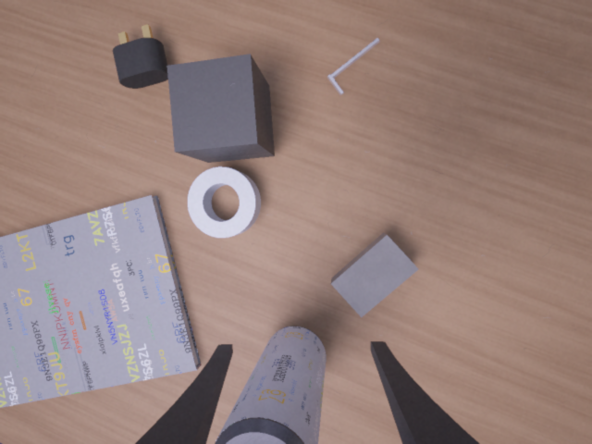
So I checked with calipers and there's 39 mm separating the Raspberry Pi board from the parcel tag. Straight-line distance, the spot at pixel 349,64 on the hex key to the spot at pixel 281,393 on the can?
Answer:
Close to 246 mm.
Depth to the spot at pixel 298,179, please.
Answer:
Maybe 284 mm.
